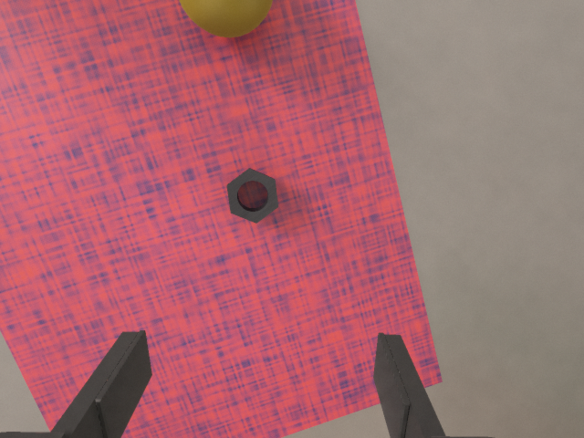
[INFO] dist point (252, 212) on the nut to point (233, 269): 5 cm
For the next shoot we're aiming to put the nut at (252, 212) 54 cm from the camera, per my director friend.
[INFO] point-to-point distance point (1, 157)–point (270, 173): 17.4 cm
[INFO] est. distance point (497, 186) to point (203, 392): 27.6 cm
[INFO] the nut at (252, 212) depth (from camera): 23.3 cm
